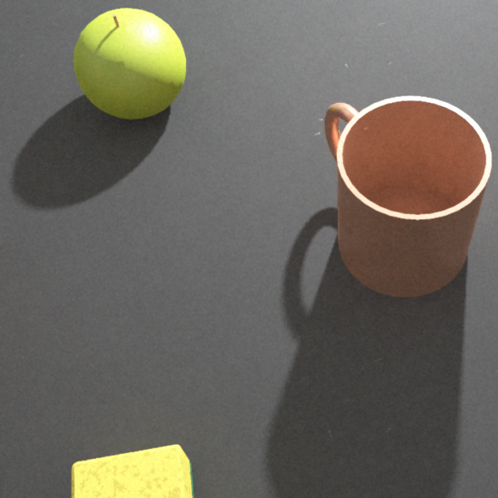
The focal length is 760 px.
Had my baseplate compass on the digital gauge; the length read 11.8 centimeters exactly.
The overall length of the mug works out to 12.9 centimeters.
